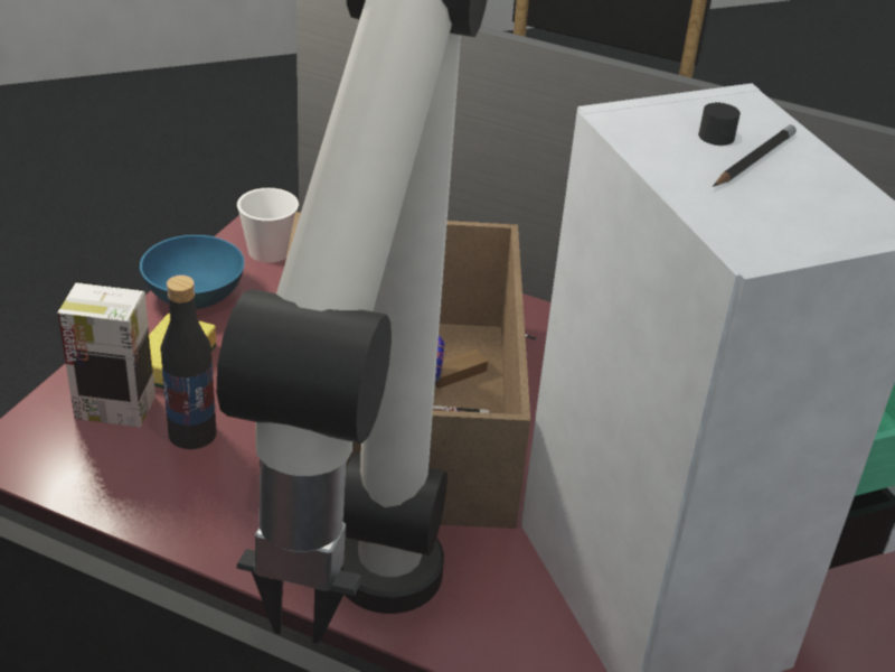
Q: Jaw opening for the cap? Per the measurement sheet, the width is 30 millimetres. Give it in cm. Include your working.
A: True span = 3.0 cm (as stated)
No estimate is needed, so the answer is 3.0 cm.
